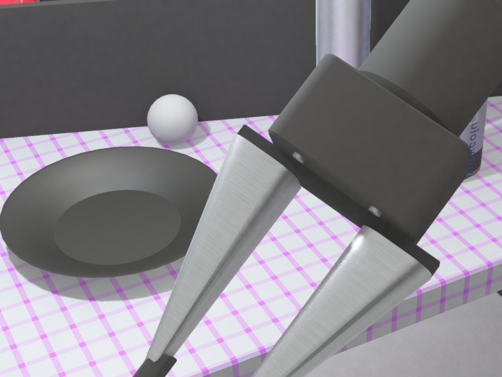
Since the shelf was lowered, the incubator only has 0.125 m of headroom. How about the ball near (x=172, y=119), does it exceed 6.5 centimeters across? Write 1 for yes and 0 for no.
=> 0
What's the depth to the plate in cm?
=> 77.9
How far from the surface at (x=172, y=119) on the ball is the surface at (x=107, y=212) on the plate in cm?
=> 10.4
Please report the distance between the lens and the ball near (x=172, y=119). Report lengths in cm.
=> 83.7
